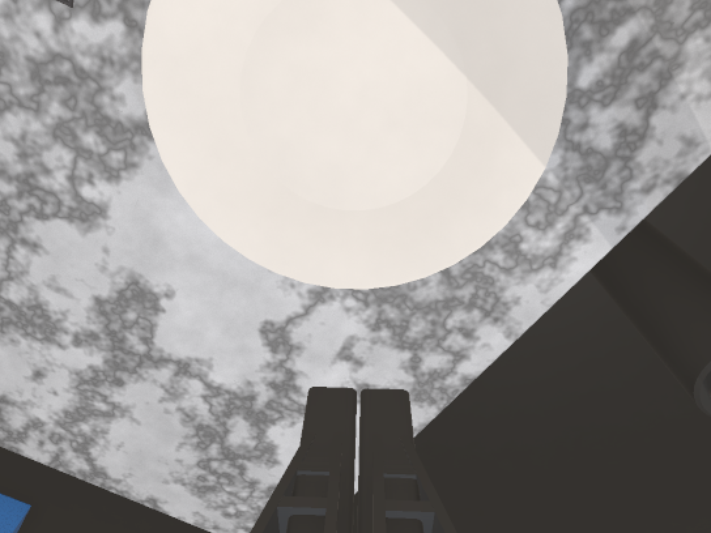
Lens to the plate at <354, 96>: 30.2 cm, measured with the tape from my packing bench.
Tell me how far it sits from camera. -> 30.2 cm
